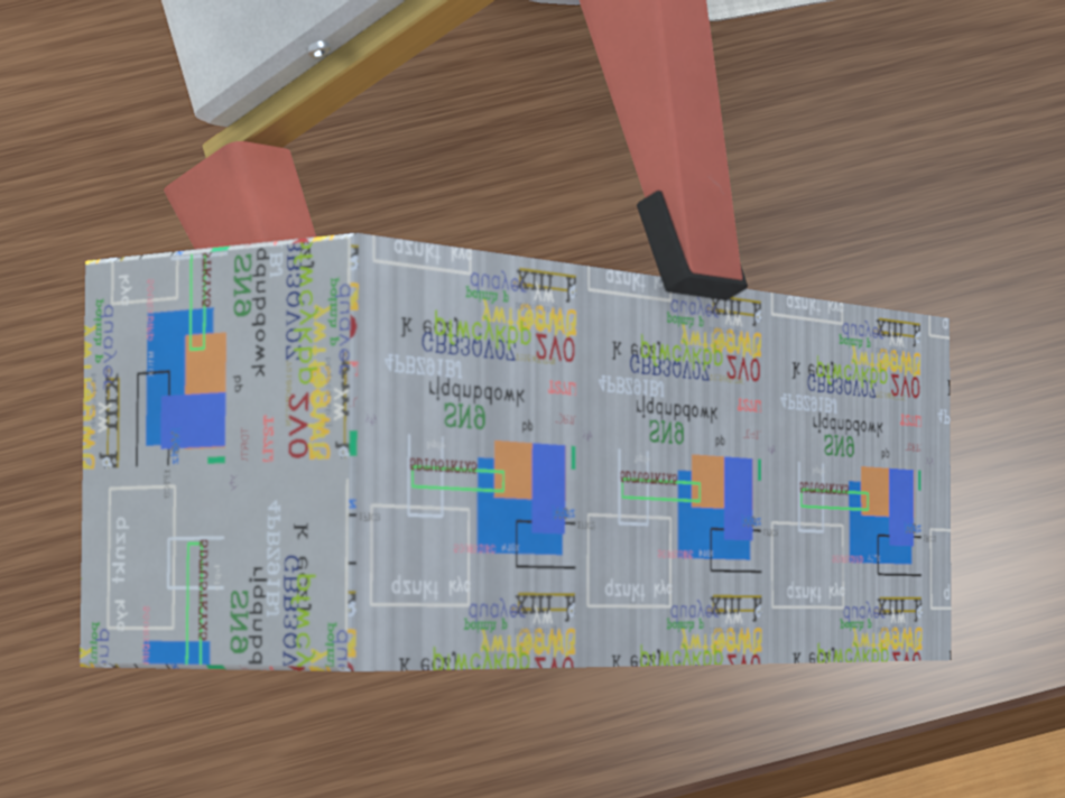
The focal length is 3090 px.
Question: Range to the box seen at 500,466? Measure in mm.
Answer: 561 mm

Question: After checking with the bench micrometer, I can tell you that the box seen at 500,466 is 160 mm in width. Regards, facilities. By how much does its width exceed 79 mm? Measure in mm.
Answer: 81 mm

